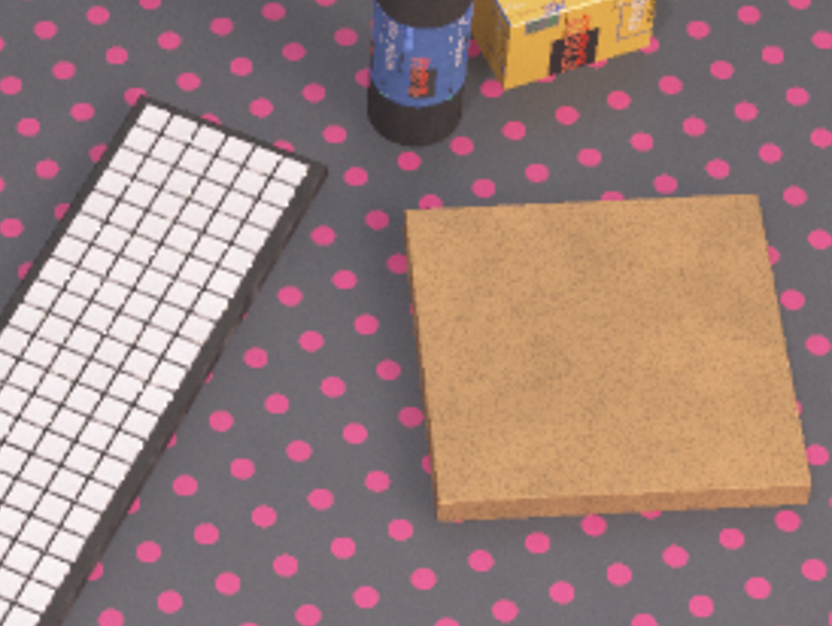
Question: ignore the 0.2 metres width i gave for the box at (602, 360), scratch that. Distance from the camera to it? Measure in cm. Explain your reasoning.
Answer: True size ≈ 21.8 cm
Edges: (420, 365), (784, 348)
Size in pixels = sqrt((784 - 420)^2 + (365 - 348)^2) = 364 px
Focal length ≈ 3810 px
Depth = focal length * true size / size in pixels = 3810 * 21.8 / 364 = 228.2 cm
